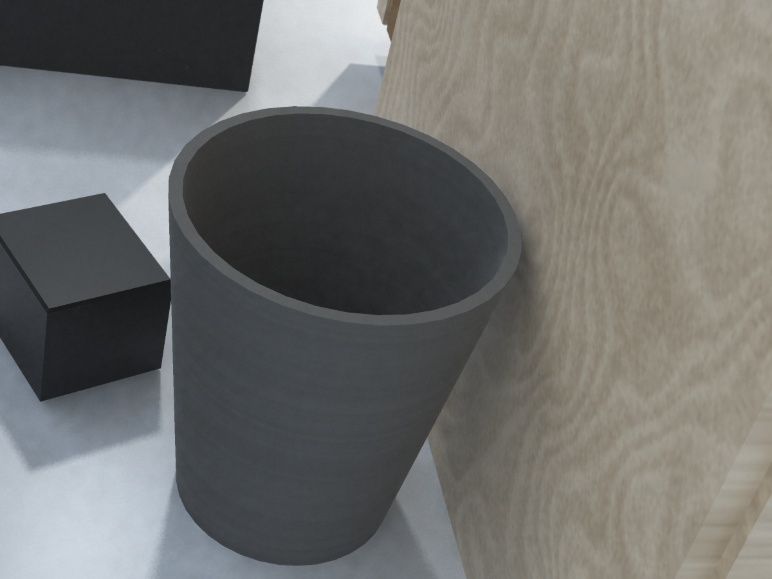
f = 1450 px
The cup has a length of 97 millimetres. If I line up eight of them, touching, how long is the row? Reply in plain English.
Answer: Going by the figure you gave, it's 776 millimetres.
